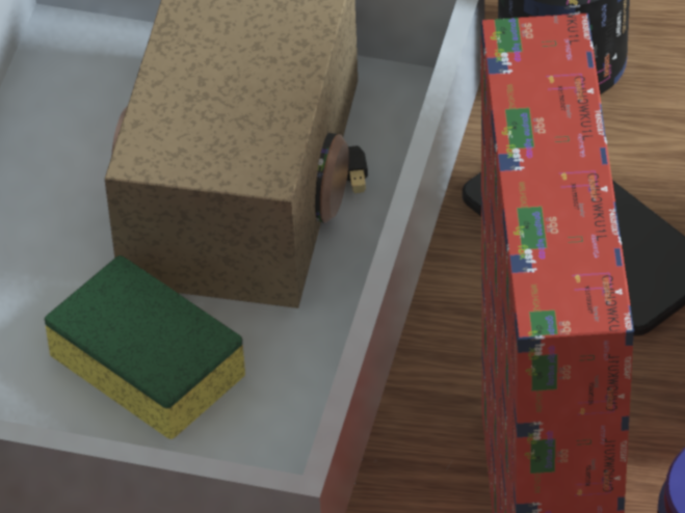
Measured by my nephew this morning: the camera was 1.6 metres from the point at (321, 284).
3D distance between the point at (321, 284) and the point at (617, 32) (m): 0.2
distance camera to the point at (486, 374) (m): 1.5
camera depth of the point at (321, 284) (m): 1.6
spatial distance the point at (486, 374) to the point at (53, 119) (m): 0.3
